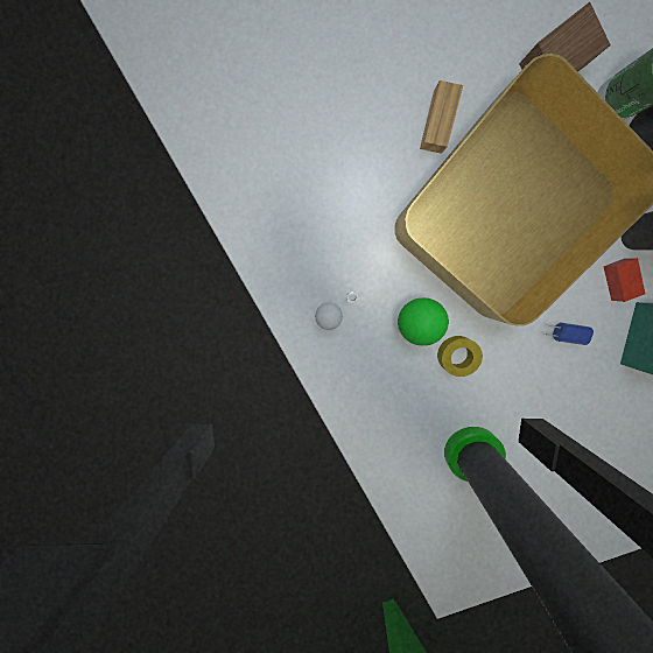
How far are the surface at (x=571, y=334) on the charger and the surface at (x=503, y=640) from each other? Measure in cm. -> 181.3
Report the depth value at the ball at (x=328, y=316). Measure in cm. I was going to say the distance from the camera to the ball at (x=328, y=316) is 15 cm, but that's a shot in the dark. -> 37.7
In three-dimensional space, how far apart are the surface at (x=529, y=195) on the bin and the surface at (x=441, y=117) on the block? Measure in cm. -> 15.9
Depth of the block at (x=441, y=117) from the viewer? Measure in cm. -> 34.1
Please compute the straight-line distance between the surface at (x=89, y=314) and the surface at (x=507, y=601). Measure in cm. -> 219.2
